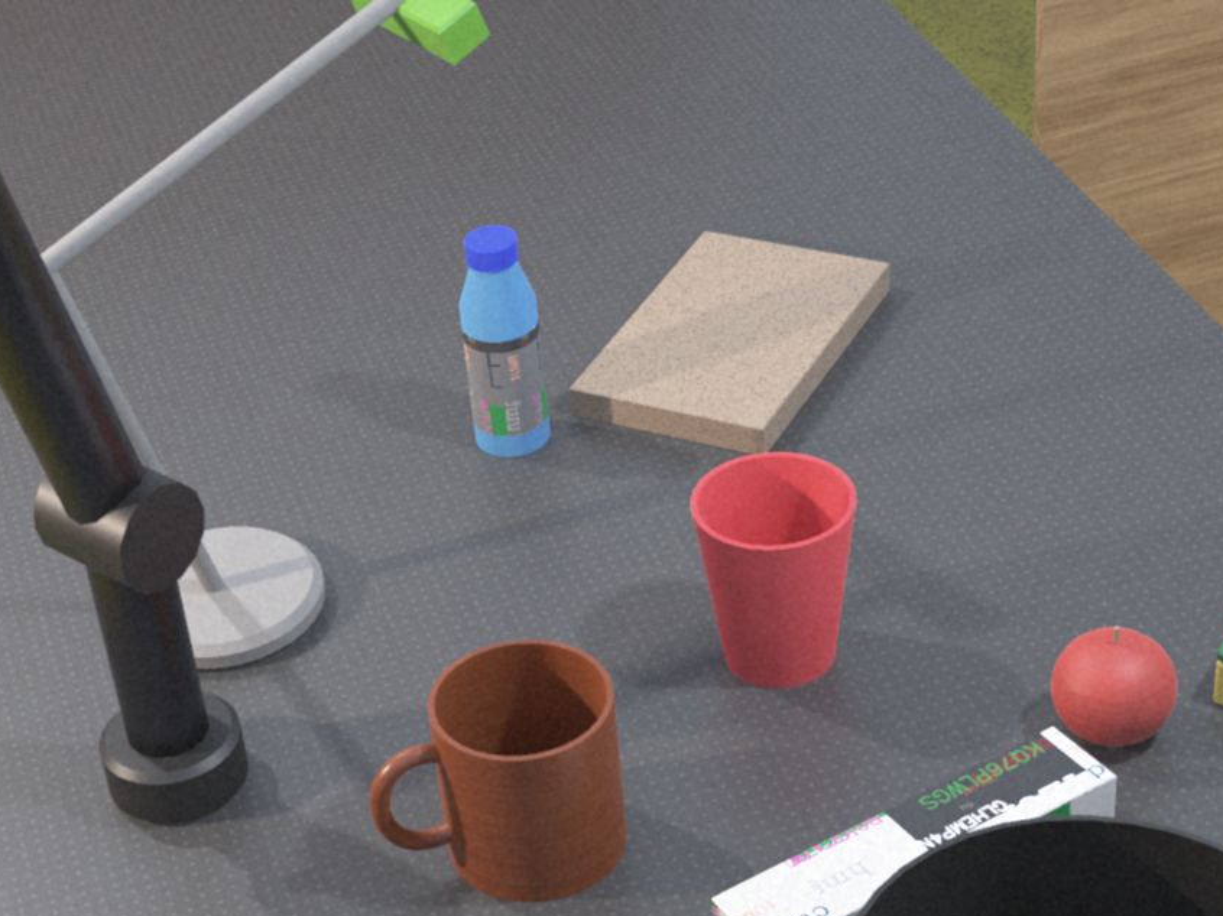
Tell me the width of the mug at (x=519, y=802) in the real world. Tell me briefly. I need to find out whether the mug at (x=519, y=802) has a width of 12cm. Looks like 11cm.
